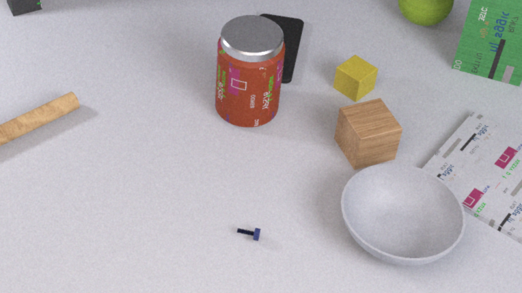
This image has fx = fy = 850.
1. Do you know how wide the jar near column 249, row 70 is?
My estimate is 0.082m.
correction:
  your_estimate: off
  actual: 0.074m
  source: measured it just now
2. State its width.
It's 0.074m, as stated.
